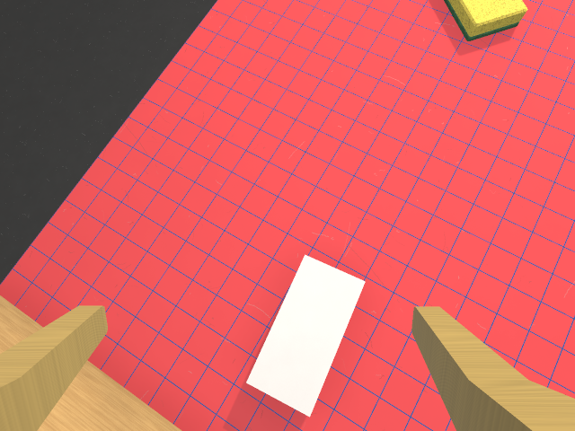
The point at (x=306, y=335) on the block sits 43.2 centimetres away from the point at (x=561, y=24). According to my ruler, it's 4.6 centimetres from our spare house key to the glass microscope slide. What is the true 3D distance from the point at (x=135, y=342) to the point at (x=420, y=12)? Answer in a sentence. From the point at (x=135, y=342) to the point at (x=420, y=12) it is 46.8 centimetres.
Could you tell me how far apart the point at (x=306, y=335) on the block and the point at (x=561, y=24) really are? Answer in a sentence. Measured point to point, the point at (x=306, y=335) on the block and the point at (x=561, y=24) are 43.2 centimetres apart.
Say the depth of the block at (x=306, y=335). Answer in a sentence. Along the camera's viewing axis, the block at (x=306, y=335) is 30.4 centimetres out.
